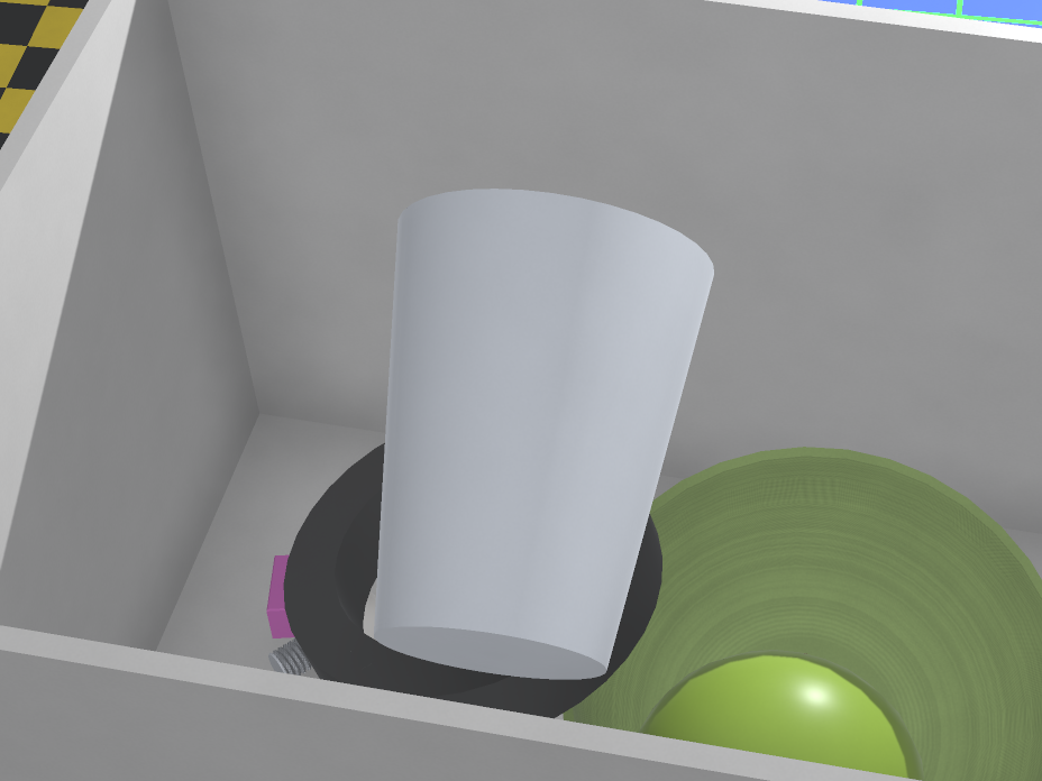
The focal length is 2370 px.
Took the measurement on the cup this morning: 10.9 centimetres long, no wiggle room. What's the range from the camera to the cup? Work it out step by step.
True span ≈ 10.9 cm (your figure)
Endpoints: (508, 674), (561, 194)
Apparent span = √((561 − 508)² + (674 − 194)²) = 483 px
Distance = focal length × true span ÷ apparent span = 2370 × 10.9 ÷ 483 = 53.5 cm
